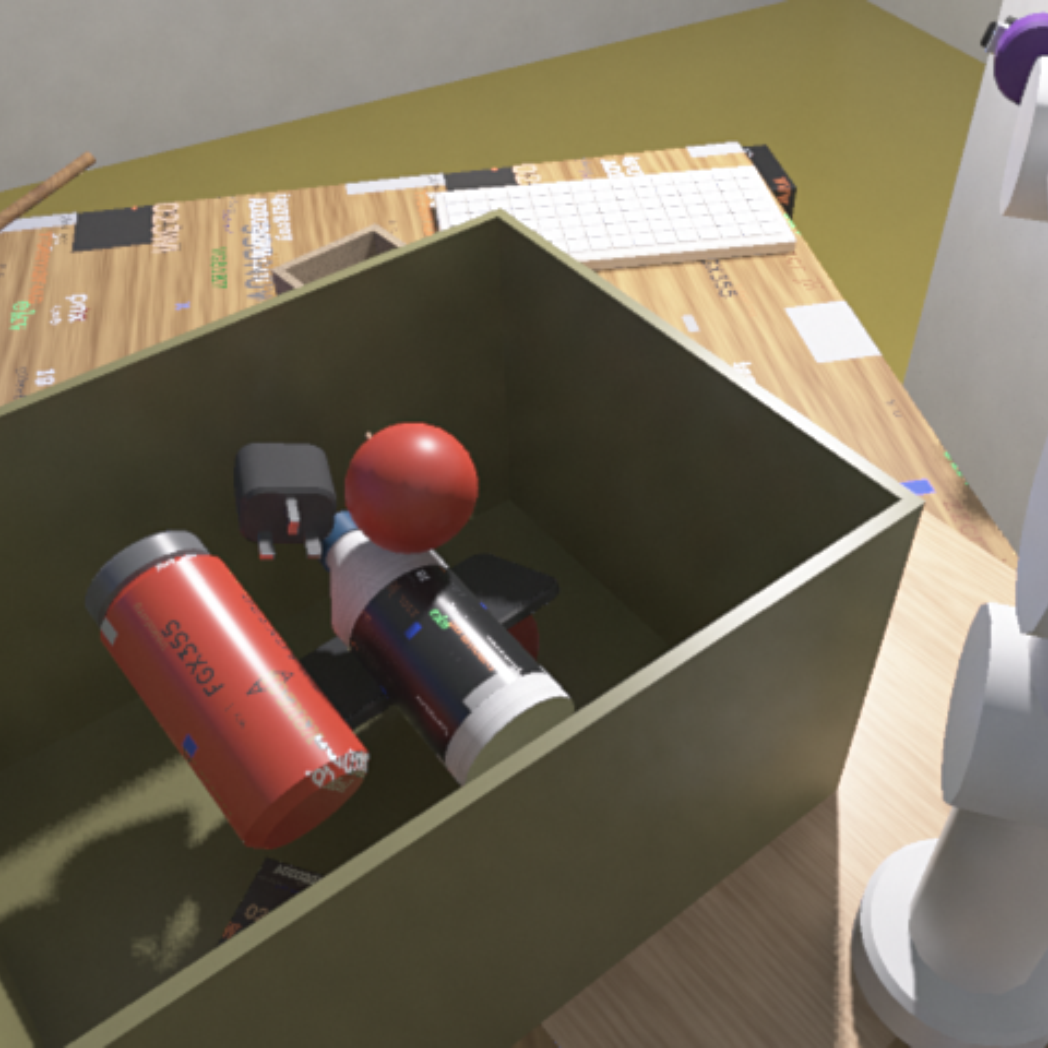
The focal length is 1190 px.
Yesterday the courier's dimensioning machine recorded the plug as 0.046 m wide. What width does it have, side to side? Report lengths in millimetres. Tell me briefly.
46 mm wide.
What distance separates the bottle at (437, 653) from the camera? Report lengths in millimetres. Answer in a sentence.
The depth is 538 mm.
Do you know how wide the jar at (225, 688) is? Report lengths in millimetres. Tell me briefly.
61 mm
